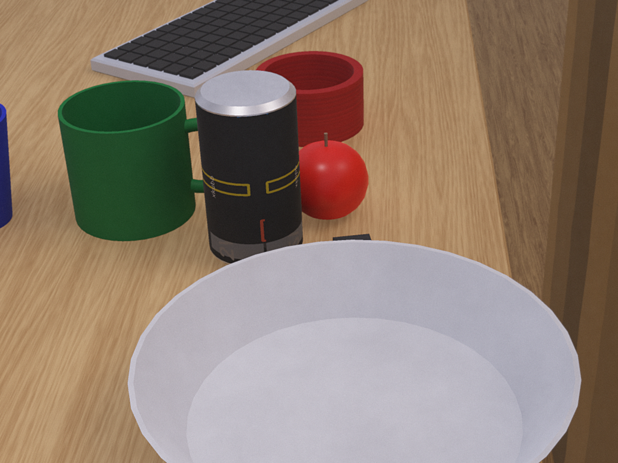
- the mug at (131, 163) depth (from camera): 75.1cm
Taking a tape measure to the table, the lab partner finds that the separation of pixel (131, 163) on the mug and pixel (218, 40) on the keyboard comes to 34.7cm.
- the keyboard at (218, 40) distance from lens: 106.7cm
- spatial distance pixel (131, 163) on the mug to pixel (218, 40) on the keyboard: 34.7cm
